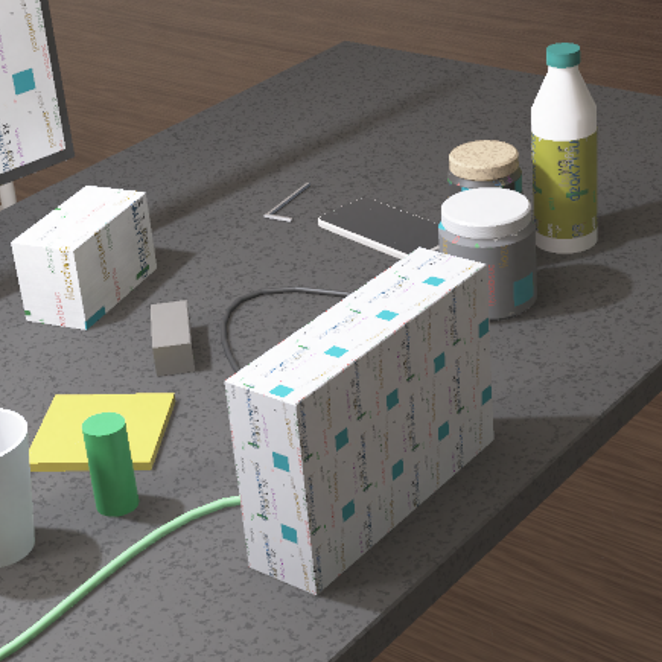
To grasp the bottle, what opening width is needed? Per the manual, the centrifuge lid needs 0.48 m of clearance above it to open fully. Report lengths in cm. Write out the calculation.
Depth ≈ 144.2 cm
Edges: (533, 148), (595, 148)
Apparent size = 595 - 533 = 62 px
Focal length ≈ 1600 px
True size = depth * apparent size / focal length = 144.2 * 62 / 1600 = 5.6 cm
